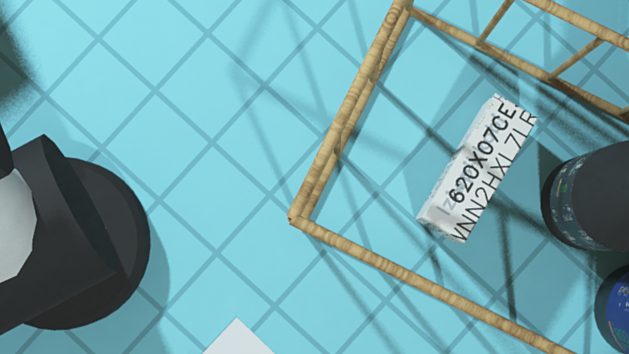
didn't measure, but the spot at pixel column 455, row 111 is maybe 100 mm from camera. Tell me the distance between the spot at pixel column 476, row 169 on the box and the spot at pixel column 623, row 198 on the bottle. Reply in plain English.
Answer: Roughly 127 mm in a straight line.
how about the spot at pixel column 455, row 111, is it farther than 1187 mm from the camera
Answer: no
